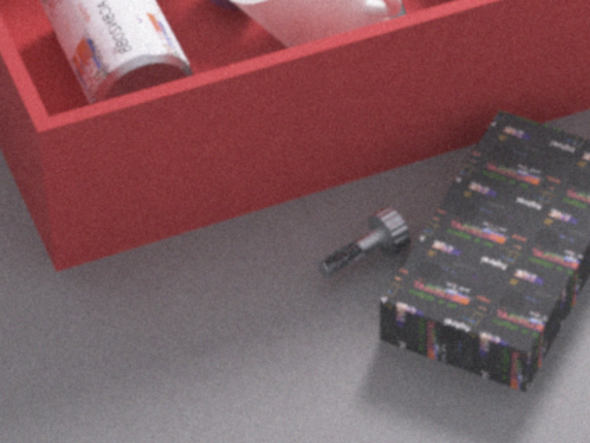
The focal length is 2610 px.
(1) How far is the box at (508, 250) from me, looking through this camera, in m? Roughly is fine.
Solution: I'd say 1.5 m.
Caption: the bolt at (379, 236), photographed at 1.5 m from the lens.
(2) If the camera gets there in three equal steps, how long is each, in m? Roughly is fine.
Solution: That would be 0.5 m.
